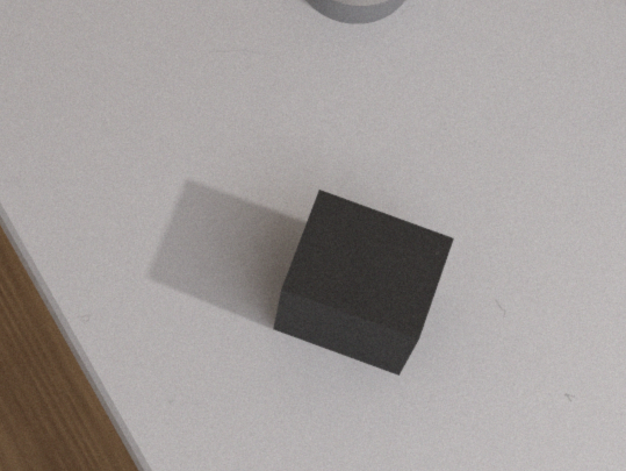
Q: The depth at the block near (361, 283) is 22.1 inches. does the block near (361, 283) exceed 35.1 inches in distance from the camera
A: No
